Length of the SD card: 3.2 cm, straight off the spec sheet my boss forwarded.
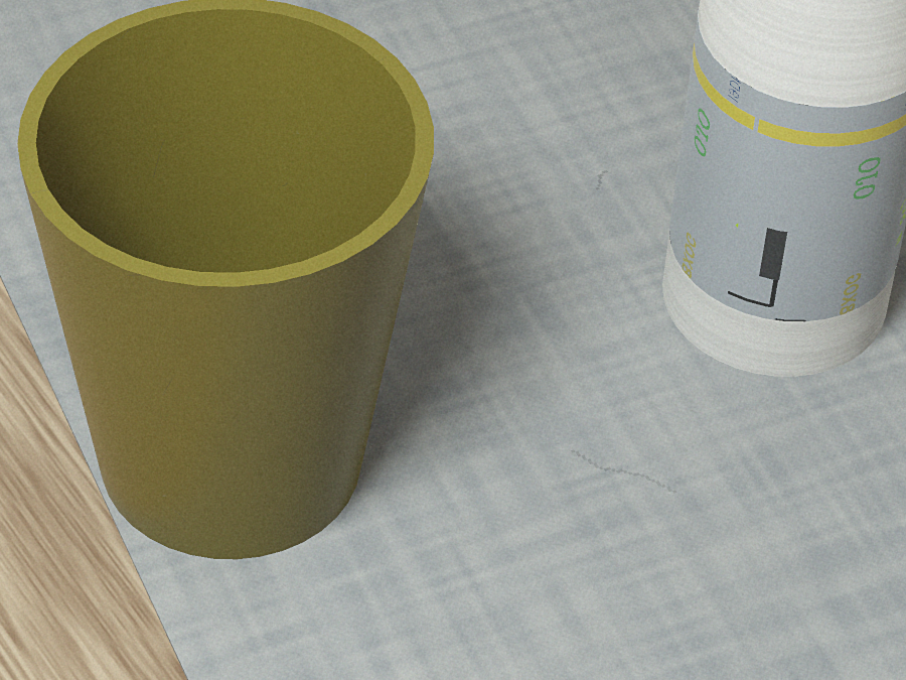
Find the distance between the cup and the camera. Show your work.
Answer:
Physical span ≈ 9.6 cm
Opposite edges: (188, 0), (326, 525)
Span in the image = √((326 - 188)² + (525 - 0)²) = 543 px
Focal length ≈ 3100 px
Distance from the camera = focal length · physical span / span in the image = 3100 · 9.6 / 543 = 54.8 cm
